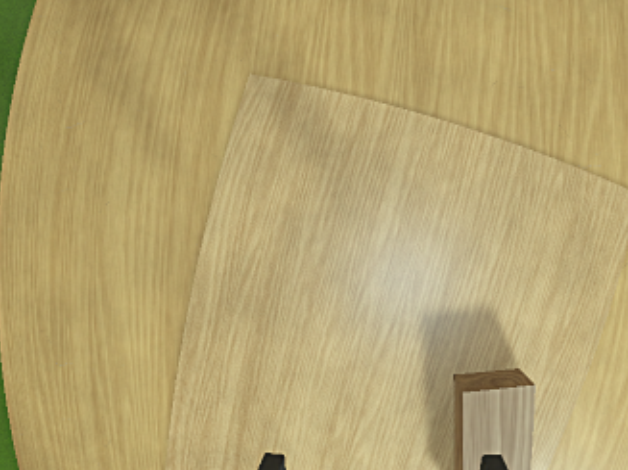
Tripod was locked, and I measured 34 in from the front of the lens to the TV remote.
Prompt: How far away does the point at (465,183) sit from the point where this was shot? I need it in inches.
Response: 9.9 in.

